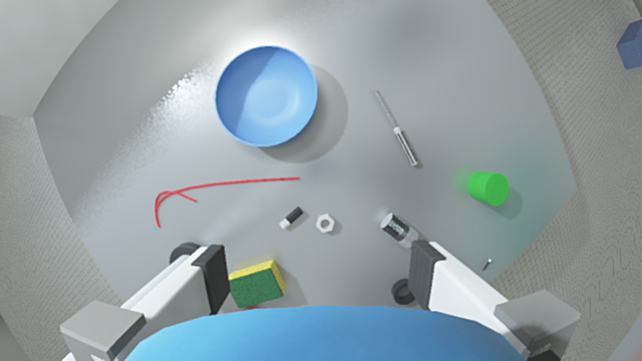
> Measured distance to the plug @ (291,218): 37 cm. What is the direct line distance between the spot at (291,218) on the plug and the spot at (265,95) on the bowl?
18 cm
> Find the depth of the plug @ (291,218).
37 cm
